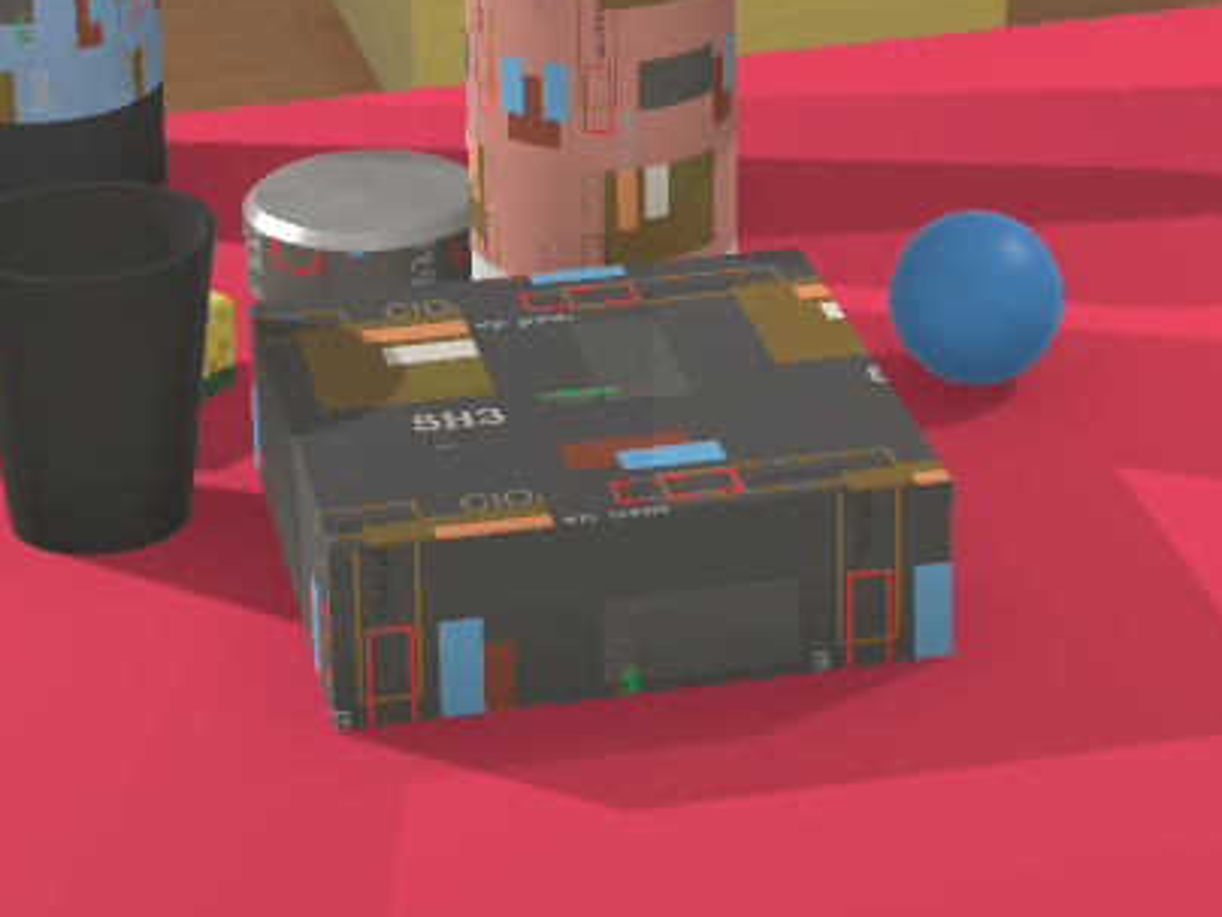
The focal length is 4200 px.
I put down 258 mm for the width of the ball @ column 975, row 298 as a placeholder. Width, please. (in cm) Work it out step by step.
Depth ≈ 135.2 cm
Endpoints: (890, 296), (1060, 296)
Span in the image = 1060 − 890 = 170 px
Actual span = depth × span in the image ÷ focal length = 135.2 × 170 ÷ 4200 = 5.5 cm
